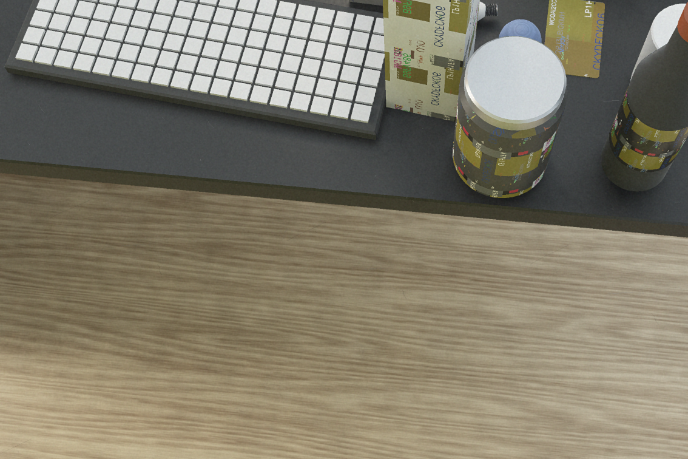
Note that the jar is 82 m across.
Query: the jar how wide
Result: Roughly 82 mm. The 82 m figure must have the wrong number or unit.
